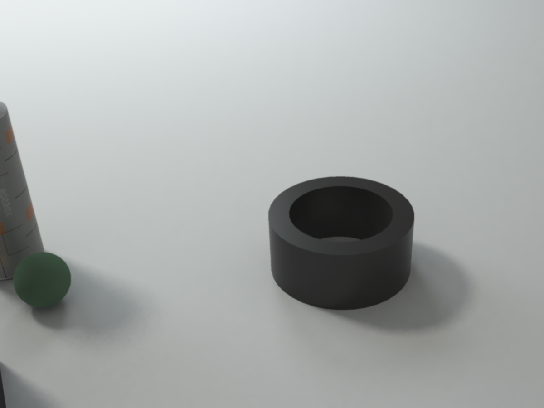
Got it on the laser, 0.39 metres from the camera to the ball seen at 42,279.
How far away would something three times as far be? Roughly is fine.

1.17 metres

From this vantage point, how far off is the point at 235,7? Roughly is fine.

approx. 0.9 metres

